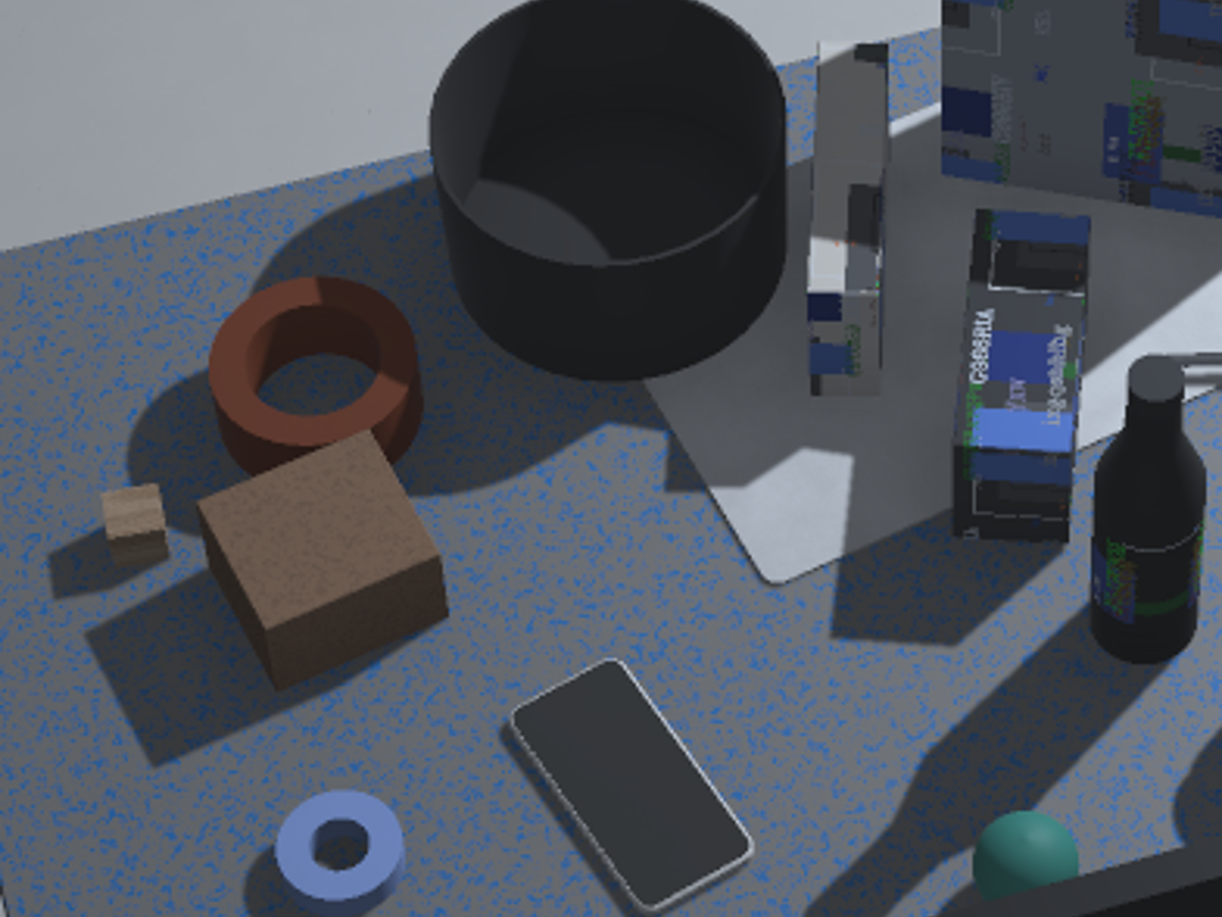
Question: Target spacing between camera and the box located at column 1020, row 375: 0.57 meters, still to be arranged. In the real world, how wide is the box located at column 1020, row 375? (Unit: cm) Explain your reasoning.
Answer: Distance ≈ 285.6 cm
Opposite edges: (961, 371), (1079, 381)
Size in the image = √((1079 − 961)² + (381 − 371)²) = 118 px
Focal length ≈ 5220 px
True size = distance × size in the image / focal length = 285.6 × 118 / 5220 = 6.5 cm
